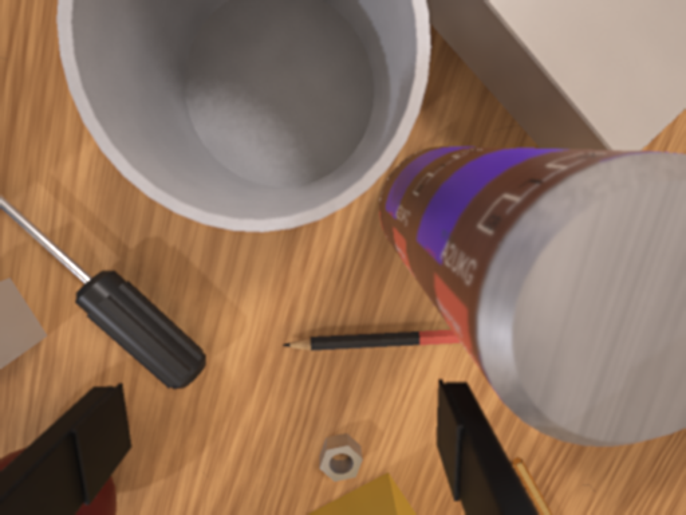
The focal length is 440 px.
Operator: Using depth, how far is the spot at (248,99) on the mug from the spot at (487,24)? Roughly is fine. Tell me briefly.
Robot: approx 0.09m
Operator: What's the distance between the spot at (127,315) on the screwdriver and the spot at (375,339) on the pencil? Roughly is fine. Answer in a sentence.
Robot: It's about 0.11m.
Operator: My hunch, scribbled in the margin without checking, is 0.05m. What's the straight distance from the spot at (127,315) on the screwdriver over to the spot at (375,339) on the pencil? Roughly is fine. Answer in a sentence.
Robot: I get 0.11m.
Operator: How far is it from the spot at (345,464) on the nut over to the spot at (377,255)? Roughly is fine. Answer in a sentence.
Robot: I'd say 0.11m.
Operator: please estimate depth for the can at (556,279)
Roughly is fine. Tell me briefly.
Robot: Roughly 0.07m from the viewpoint.
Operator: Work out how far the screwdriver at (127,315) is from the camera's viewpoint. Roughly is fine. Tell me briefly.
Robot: Around 0.18m.
